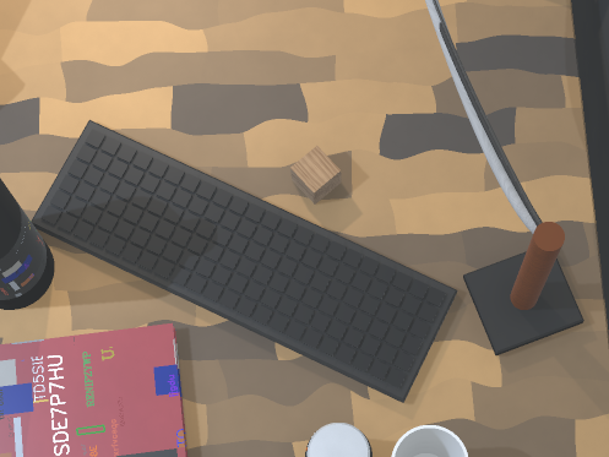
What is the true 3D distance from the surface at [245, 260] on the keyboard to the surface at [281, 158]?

around 12 cm

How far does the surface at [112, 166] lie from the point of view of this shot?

around 155 cm

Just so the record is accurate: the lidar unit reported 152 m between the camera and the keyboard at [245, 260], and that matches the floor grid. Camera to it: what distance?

It looks closer to 152 cm, so I'd double-check that 152 m.

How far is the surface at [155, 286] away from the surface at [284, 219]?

around 15 cm

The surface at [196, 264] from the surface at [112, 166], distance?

around 14 cm

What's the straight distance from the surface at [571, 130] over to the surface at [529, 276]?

around 25 cm

